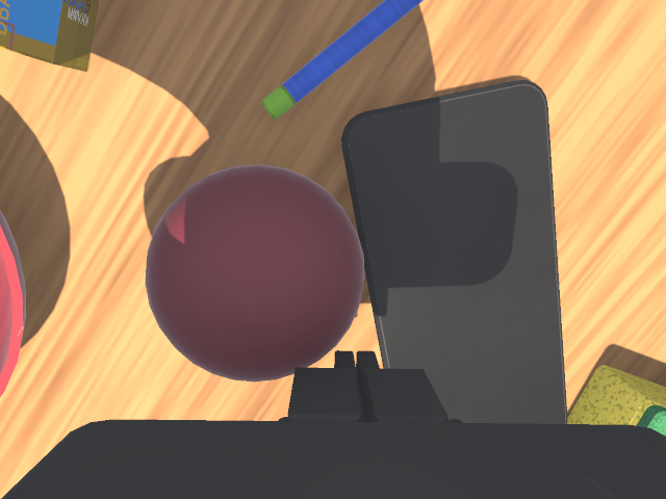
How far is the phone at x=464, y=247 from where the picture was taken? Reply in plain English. 180 mm.
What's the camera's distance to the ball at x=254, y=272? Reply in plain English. About 115 mm from the camera.
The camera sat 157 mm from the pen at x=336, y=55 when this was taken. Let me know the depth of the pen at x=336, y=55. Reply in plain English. I'll go with the given 157 mm.
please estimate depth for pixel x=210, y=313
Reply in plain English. 117 mm.
